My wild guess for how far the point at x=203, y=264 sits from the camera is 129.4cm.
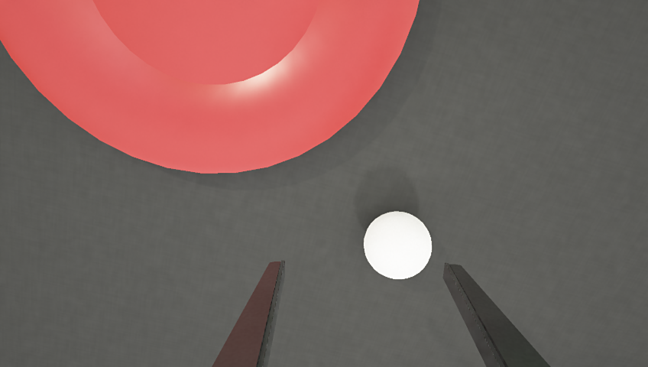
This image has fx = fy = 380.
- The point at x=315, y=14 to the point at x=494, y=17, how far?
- around 7.7cm
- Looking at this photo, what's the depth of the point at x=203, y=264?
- around 20.5cm
